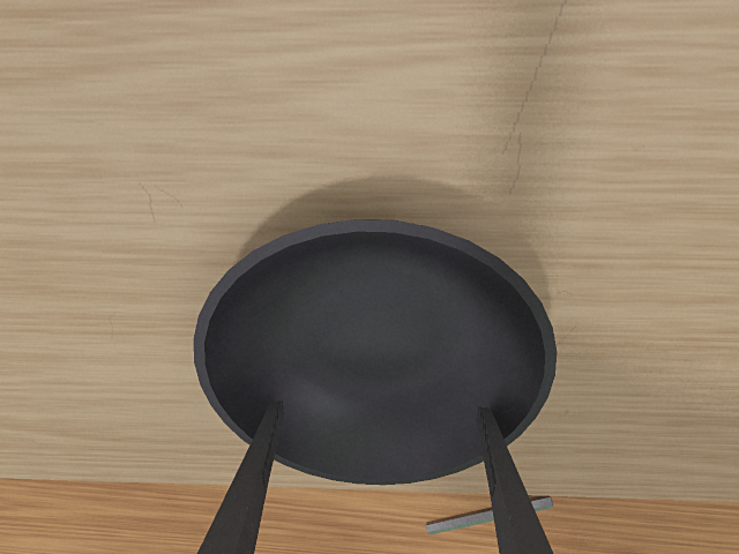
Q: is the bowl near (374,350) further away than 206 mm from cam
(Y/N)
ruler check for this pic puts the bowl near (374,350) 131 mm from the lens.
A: N
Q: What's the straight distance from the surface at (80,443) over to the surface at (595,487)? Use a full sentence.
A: In the real scene, the surface at (80,443) and the surface at (595,487) are separated by 188 mm, point to point.
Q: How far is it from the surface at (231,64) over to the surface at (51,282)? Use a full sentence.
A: In the real scene, the surface at (231,64) and the surface at (51,282) are separated by 81 mm, point to point.
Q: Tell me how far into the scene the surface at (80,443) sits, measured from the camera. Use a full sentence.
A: The camera sees the surface at (80,443) at a depth of 166 mm.
